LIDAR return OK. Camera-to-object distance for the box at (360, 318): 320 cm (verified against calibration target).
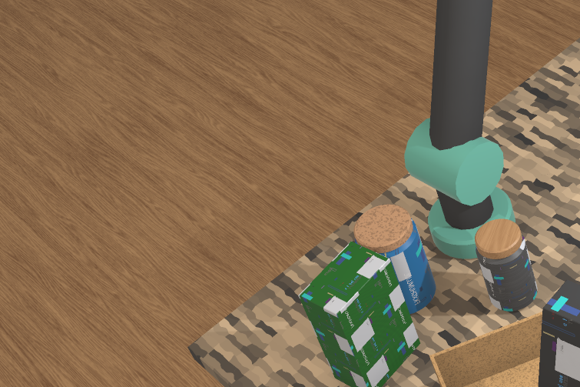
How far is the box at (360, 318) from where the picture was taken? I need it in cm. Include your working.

Depth = 320.0 cm (from the question)
No estimate is needed, so the answer is 320.0 cm.
